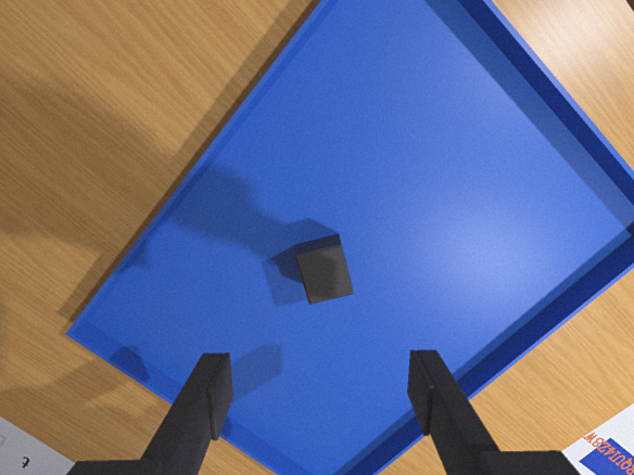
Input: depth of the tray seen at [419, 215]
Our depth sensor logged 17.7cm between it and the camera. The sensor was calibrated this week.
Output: 17.7cm
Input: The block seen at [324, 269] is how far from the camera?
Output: 16.1cm
